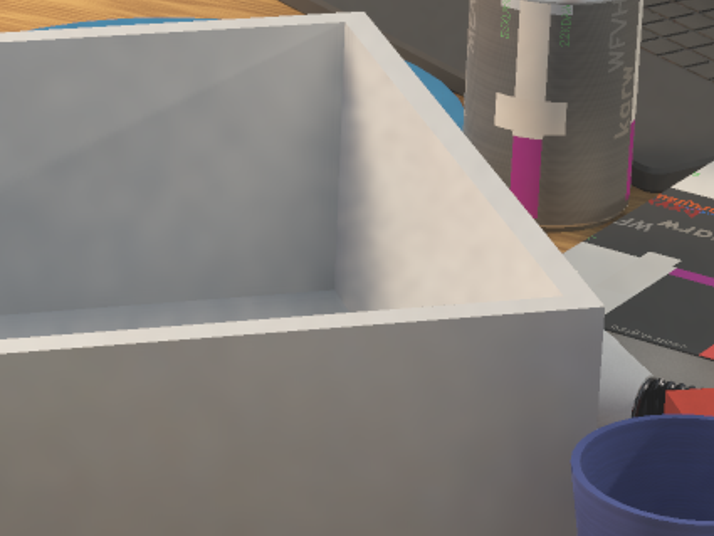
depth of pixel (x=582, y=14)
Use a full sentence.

The distance from the camera to pixel (x=582, y=14) is 1.64 m.

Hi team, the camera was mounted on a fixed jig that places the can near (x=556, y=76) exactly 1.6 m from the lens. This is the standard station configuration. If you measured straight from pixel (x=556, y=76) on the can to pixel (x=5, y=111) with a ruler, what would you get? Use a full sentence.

As the crow flies, pixel (x=556, y=76) on the can to pixel (x=5, y=111) is 0.24 m.

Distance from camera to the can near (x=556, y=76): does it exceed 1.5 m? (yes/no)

yes

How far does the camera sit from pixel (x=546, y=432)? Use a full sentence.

Relative to the camera, pixel (x=546, y=432) sits at a depth of 1.28 m.

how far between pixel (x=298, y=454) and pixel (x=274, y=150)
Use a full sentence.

Measured in 3D, the distance from pixel (x=298, y=454) to pixel (x=274, y=150) is 0.29 m.

